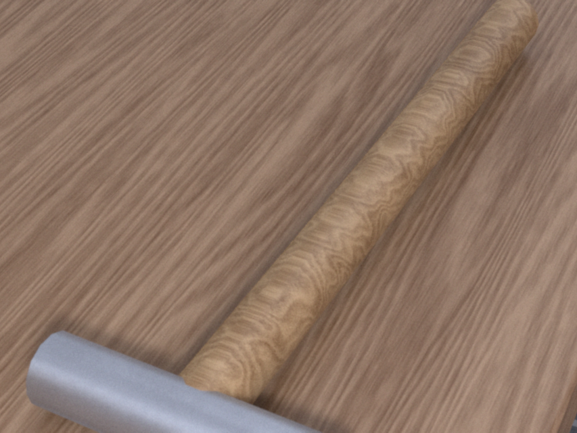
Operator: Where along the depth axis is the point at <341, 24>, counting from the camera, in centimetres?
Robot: About 61cm from the camera.
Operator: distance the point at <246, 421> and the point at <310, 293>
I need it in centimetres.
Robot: ~7cm
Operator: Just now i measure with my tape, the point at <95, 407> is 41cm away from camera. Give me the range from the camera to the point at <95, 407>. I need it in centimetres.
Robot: That's 41cm.
